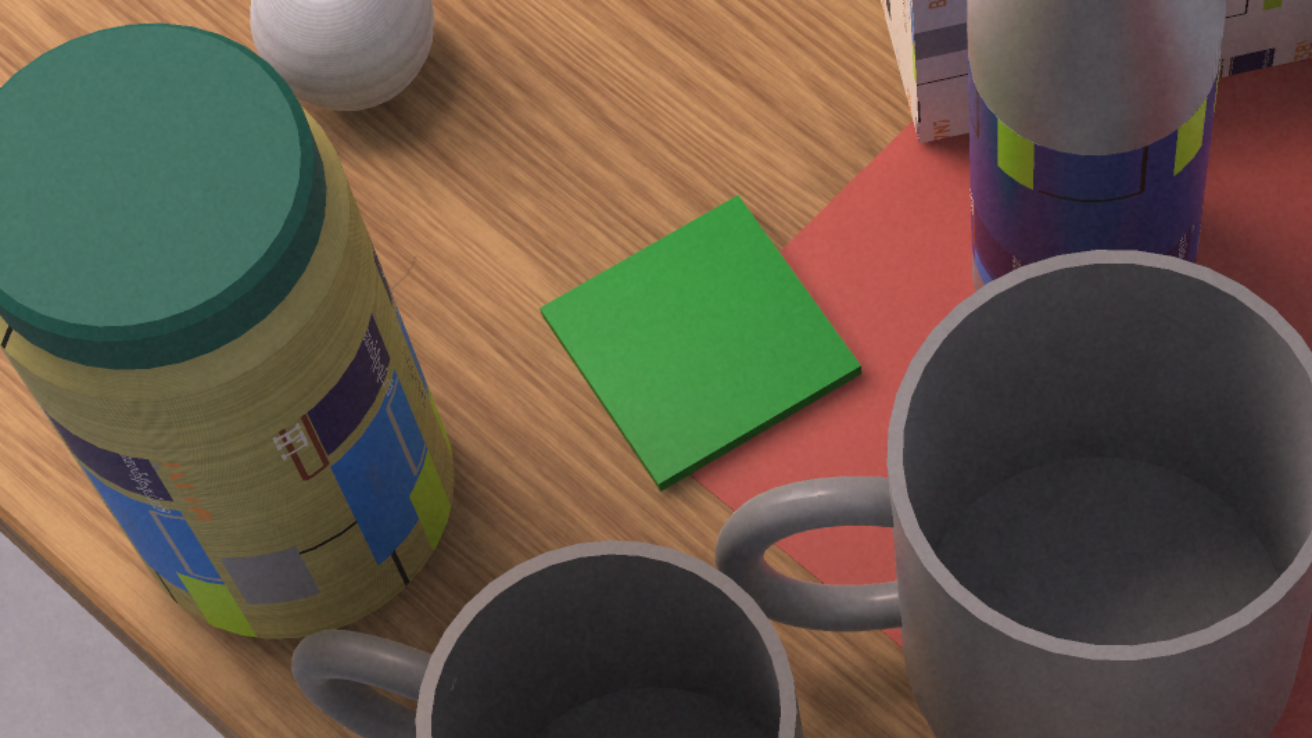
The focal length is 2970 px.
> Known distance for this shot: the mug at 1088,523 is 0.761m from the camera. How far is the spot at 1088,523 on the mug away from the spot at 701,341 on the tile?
0.115m
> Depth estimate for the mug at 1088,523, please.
0.761m
